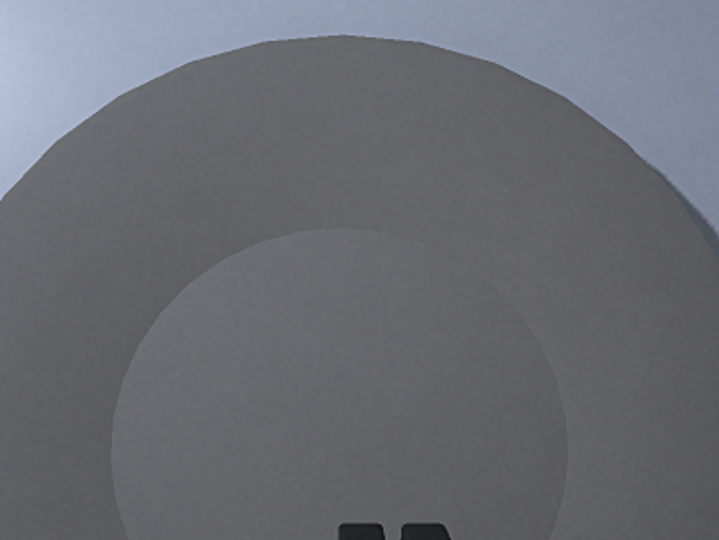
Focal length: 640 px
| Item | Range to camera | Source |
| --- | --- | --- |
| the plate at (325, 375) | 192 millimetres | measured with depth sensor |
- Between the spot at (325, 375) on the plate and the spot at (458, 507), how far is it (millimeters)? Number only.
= 58
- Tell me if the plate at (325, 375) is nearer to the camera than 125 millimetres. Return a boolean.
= False
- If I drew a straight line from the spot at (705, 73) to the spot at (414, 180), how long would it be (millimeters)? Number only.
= 94
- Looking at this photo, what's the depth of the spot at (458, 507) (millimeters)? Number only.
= 196
